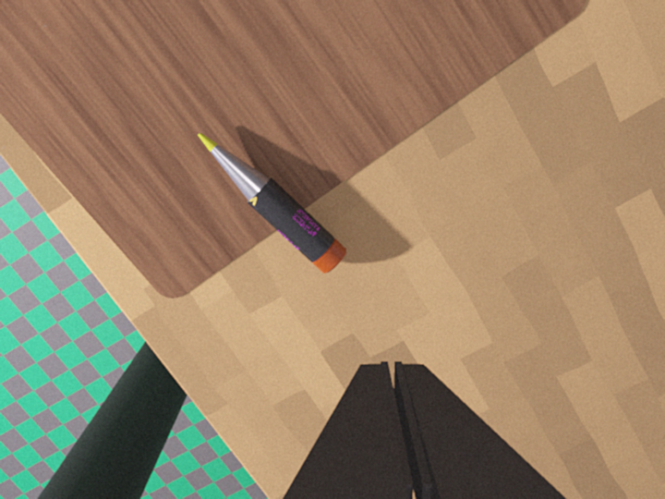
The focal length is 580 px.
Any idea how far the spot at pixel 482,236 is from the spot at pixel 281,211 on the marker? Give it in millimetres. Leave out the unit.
115
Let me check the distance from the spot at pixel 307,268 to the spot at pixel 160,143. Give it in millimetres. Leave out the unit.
106
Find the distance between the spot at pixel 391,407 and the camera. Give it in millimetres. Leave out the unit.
83
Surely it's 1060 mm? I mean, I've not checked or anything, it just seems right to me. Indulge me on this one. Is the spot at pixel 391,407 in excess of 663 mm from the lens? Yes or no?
no
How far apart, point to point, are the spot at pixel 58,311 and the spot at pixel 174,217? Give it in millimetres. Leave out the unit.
1210
